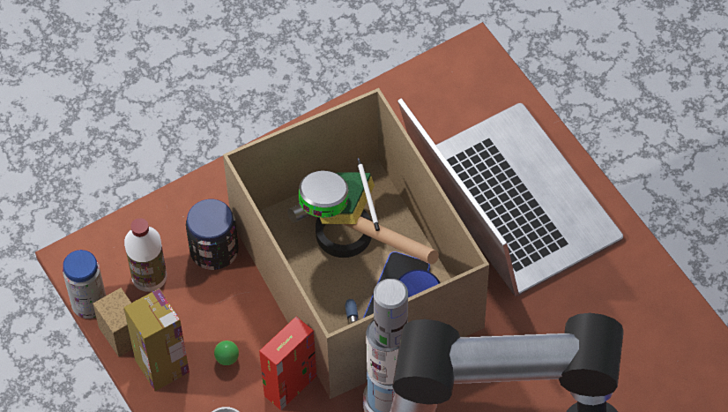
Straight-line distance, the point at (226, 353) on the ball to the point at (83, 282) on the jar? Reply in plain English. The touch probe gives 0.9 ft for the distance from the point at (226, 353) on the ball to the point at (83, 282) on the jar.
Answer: The stated value is 0.9 ft.
